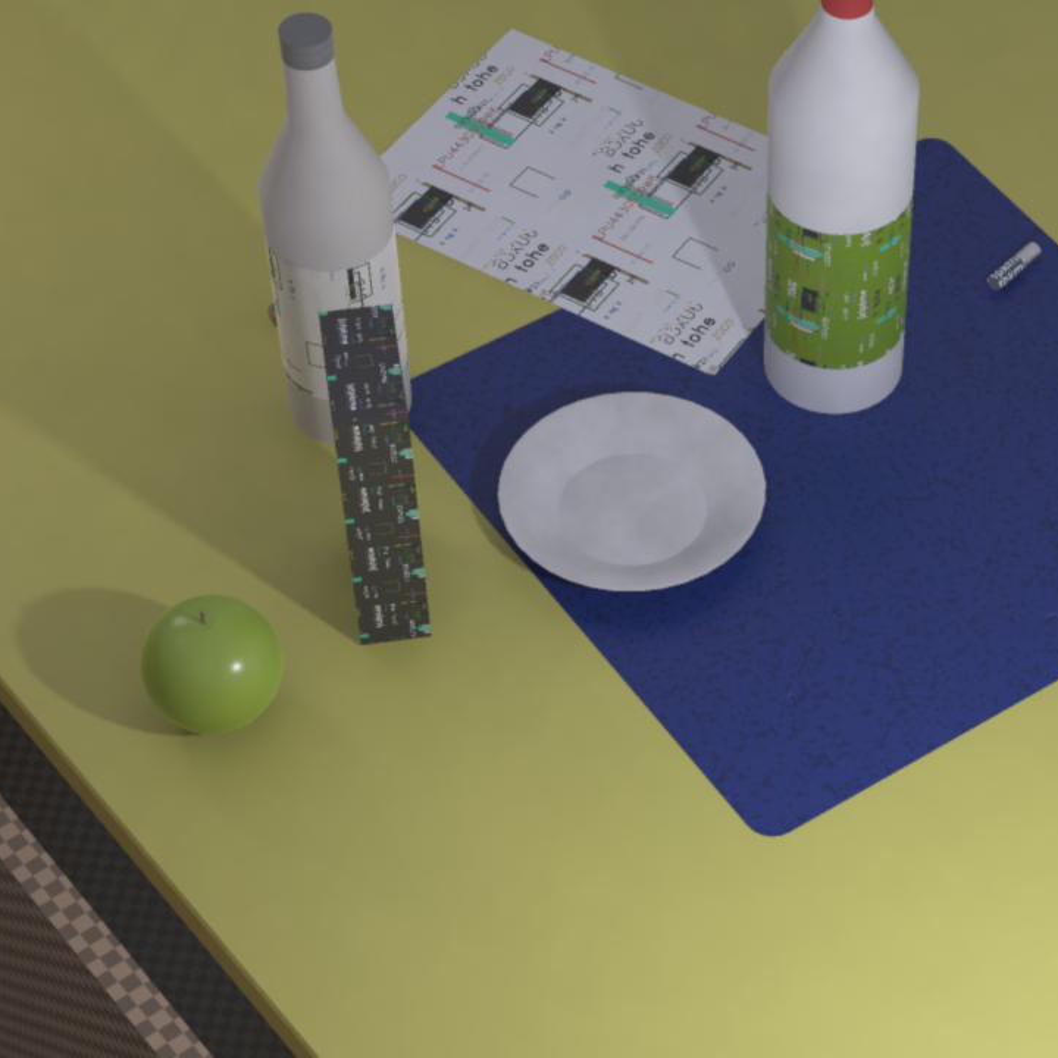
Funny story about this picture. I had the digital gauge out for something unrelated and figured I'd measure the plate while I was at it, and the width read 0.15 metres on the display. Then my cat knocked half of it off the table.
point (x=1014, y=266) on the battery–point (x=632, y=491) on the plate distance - 0.29 metres
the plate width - 0.15 metres
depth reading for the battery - 1.99 metres
